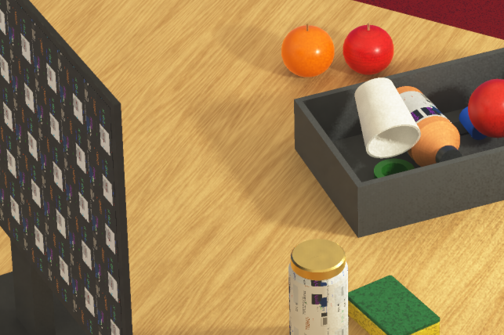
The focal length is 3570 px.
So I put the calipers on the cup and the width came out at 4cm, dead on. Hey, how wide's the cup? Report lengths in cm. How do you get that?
Physical size ≈ 4.0 cm (given)
Answer: 4.0 cm
